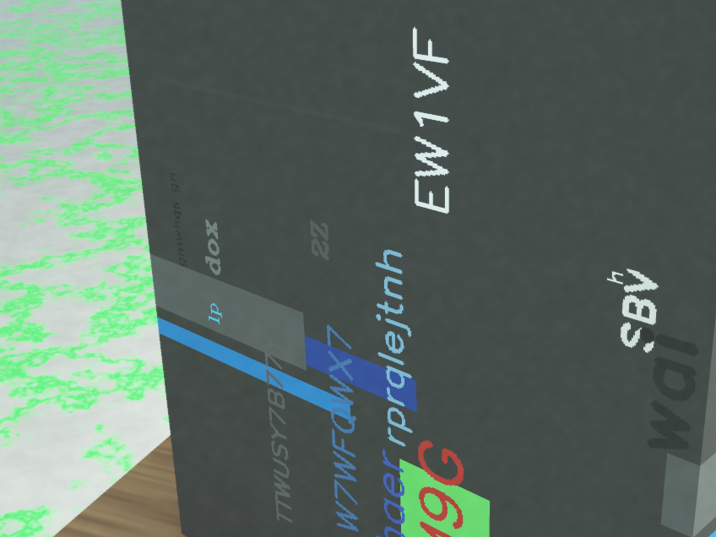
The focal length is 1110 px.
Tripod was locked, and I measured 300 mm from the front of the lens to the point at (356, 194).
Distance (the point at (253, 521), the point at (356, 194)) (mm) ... 143
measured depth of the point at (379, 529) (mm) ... 337
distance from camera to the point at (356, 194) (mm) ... 300
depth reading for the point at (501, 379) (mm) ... 283
